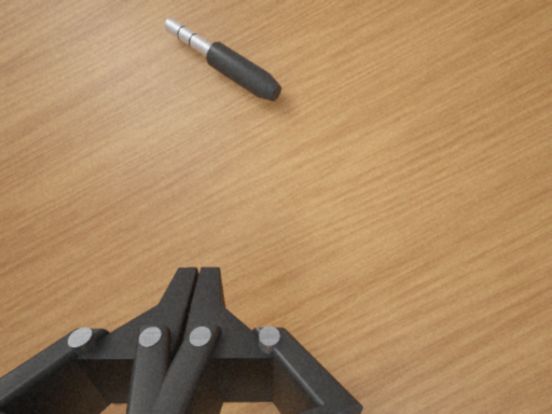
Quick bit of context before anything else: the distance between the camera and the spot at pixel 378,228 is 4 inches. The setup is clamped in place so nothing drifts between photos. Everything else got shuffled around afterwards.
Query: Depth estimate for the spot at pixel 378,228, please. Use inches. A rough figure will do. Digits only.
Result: 4
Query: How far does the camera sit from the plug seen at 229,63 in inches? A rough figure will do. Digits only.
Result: 4
